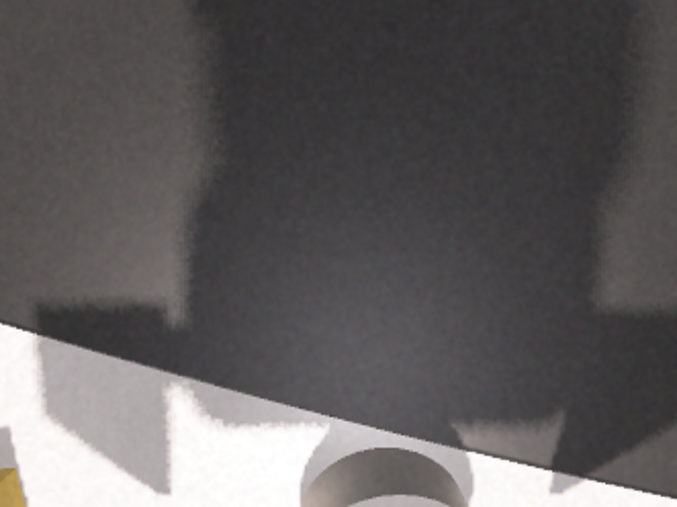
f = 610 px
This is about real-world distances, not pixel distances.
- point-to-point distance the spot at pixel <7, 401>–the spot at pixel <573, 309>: 12.9 cm
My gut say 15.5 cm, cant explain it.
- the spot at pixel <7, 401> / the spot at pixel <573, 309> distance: 12.9 cm
